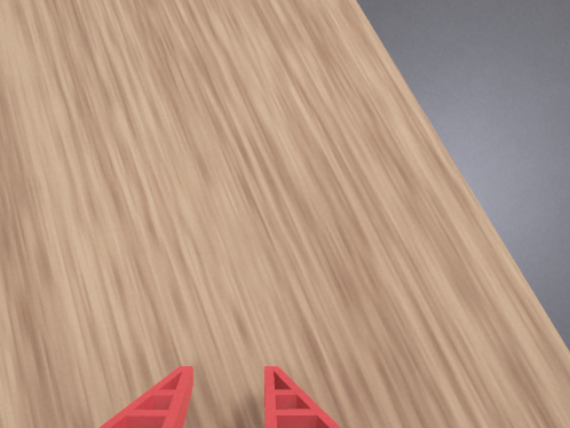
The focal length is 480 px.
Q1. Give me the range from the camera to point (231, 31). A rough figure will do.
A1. roughly 22 centimeters

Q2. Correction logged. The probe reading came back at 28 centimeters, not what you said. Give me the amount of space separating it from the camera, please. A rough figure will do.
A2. 28 centimeters

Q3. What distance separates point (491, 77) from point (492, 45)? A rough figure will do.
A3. roughly 12 centimeters

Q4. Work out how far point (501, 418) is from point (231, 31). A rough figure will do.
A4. roughly 24 centimeters

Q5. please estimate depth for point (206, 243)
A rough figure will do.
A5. roughly 23 centimeters

